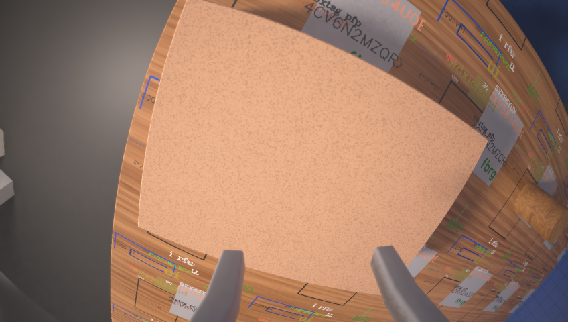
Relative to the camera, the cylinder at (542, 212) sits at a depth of 7.2 inches.
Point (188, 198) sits 6.2 inches from the camera.
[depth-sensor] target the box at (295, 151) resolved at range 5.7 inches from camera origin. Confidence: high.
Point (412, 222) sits 6.6 inches from the camera.
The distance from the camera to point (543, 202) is 7.4 inches.
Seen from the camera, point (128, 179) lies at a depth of 8.5 inches.
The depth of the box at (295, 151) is 5.7 inches.
